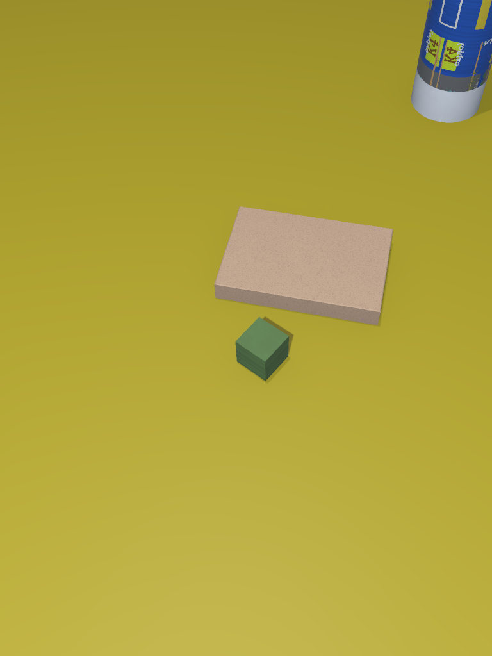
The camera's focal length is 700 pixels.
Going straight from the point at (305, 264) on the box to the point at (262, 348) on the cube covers 0.105 metres.
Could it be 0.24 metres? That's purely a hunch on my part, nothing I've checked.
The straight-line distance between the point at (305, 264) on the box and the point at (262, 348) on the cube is 0.105 metres.
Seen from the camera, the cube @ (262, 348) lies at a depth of 0.571 metres.
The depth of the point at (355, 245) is 0.644 metres.
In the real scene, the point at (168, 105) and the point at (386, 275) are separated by 0.337 metres, point to point.
